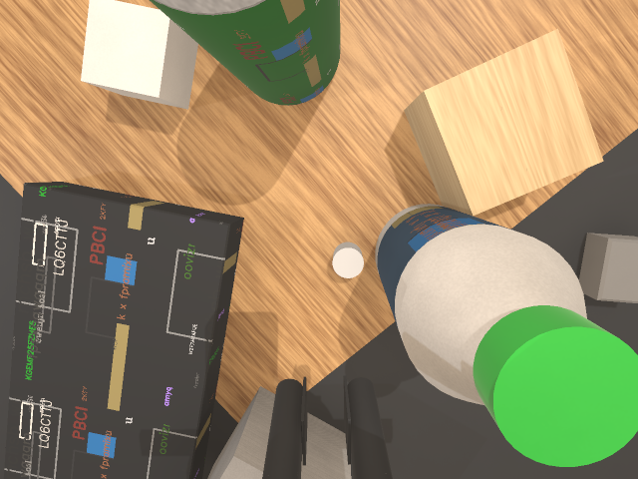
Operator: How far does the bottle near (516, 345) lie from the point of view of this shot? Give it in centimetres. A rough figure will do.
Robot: 8
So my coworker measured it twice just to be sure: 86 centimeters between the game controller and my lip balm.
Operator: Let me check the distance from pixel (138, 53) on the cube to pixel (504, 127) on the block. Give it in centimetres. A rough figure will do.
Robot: 16
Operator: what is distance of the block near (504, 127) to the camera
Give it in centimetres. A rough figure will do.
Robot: 16
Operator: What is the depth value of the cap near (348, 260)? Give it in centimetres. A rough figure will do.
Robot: 21
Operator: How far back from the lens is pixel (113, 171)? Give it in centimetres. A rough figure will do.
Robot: 23
